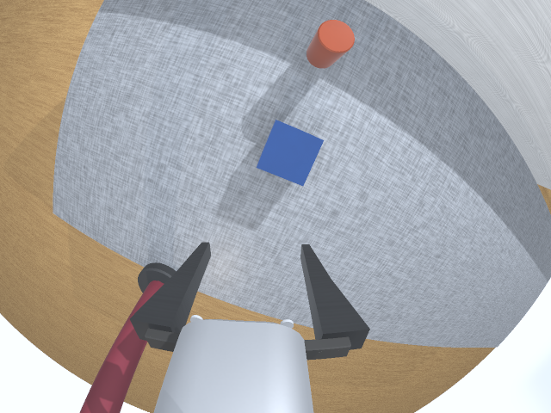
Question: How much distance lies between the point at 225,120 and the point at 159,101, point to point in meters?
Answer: 0.1 m.

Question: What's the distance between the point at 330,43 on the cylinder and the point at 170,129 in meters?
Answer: 0.227 m.

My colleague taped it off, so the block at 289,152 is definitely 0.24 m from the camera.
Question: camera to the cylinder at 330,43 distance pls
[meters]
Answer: 0.18 m.

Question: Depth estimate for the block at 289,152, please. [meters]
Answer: 0.24 m.

